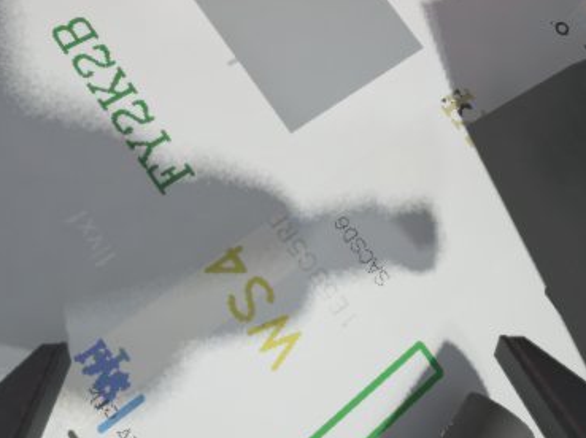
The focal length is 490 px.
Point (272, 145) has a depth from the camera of 149 mm.
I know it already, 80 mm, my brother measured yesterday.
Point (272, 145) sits 80 mm from the camera.
